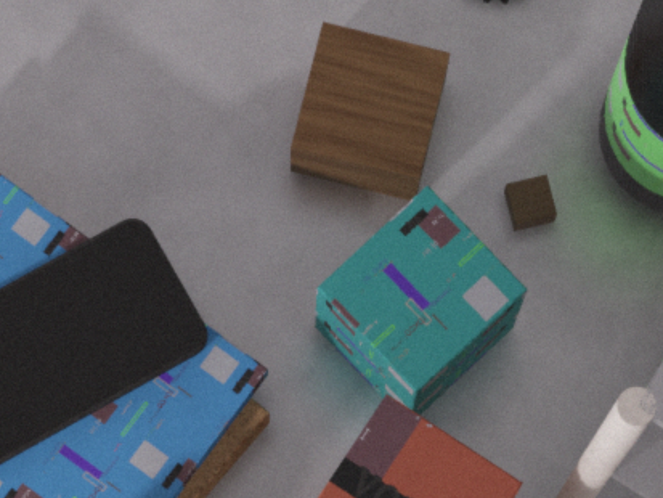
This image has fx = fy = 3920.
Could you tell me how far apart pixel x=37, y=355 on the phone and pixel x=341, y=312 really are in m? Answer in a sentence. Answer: The distance from pixel x=37, y=355 on the phone to pixel x=341, y=312 is 0.16 m.
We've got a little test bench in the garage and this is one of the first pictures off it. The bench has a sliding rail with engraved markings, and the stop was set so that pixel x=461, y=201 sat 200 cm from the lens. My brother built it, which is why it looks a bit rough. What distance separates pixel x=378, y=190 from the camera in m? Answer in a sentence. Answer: Along the camera's viewing axis, pixel x=378, y=190 is 1.99 m out.
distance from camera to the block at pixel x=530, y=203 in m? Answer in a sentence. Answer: The depth of the block at pixel x=530, y=203 is 1.98 m.
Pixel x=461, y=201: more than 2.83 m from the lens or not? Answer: no
